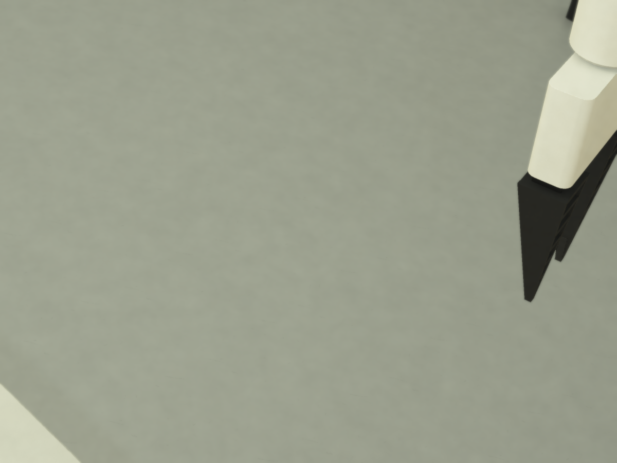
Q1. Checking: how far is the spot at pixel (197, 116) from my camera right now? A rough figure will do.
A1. 113 in

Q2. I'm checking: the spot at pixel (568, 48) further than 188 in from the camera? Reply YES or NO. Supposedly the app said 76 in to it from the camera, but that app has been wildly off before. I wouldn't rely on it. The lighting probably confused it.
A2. NO

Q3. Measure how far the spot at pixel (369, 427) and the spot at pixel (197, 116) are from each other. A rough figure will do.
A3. 39 in

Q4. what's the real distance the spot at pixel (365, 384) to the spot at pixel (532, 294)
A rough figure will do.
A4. 62 in

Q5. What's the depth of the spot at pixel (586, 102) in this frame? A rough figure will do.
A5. 25 in

